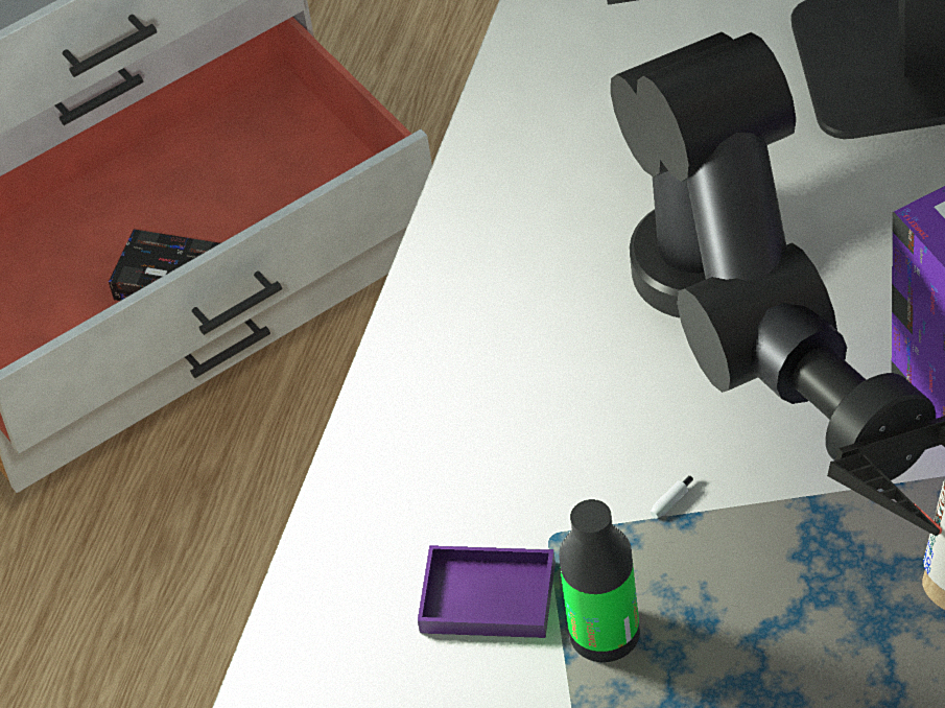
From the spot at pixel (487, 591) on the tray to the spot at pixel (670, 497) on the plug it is 0.16 m.
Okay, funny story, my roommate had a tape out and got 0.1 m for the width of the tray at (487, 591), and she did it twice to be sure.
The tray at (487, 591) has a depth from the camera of 2.41 m.
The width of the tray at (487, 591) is 0.1 m.
